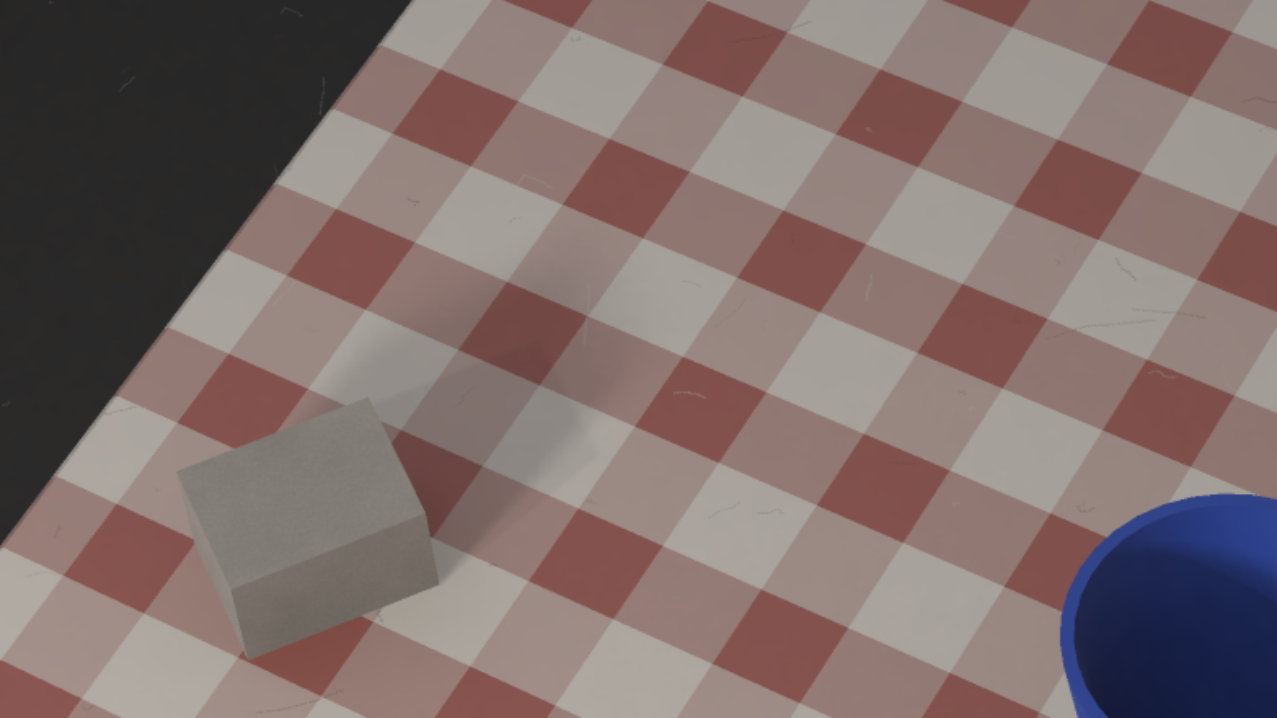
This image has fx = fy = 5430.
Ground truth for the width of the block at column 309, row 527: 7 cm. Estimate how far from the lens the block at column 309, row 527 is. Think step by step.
Real size ≈ 7.0 cm (given)
Opposite edges: (206, 568), (411, 487)
Apparent size = √((411 - 206)² + (568 - 487)²) = 220 px
Depth = focal length · real size / apparent size = 5430 · 7.0 / 220 = 172.8 cm
